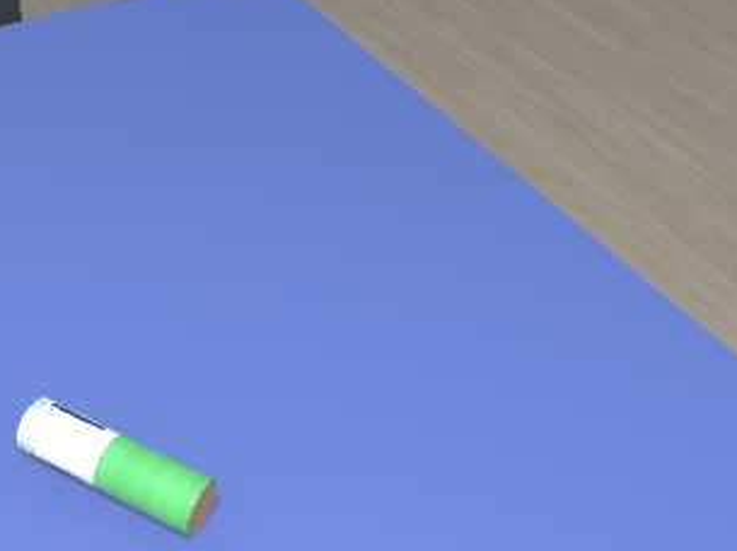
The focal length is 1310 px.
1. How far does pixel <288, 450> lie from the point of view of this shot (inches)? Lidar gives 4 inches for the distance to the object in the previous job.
About 13.2 inches
